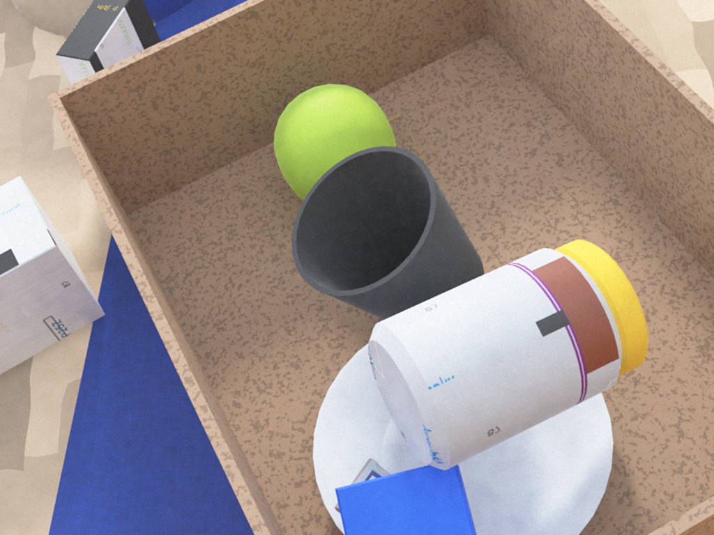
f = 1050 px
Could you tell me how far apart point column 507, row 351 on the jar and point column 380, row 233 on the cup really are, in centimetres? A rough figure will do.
16 centimetres
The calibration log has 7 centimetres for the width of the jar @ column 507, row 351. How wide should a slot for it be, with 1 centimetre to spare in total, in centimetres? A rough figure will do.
8 centimetres
